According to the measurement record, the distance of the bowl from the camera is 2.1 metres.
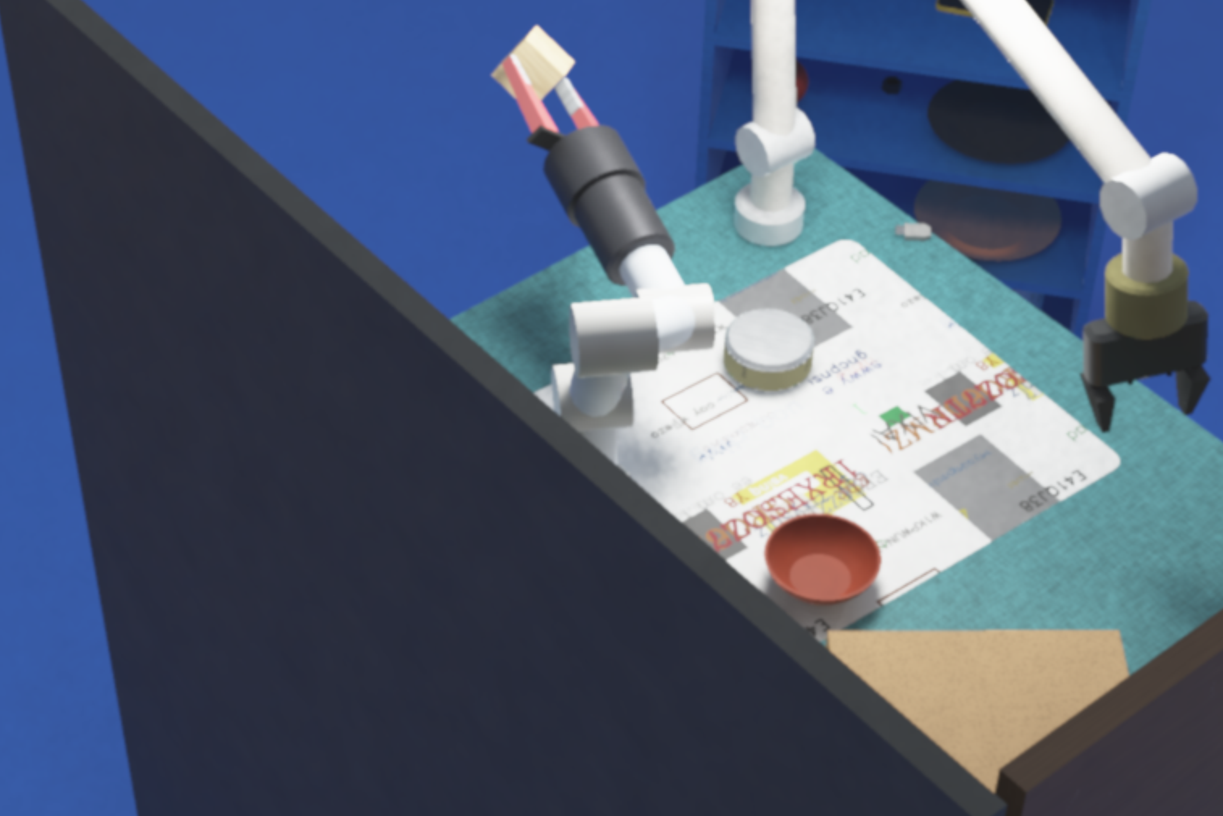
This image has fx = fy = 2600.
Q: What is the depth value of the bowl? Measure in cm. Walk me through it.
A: Depth: about 210.0 cm (your figure)
No estimate is needed, so the answer is 210.0 cm.
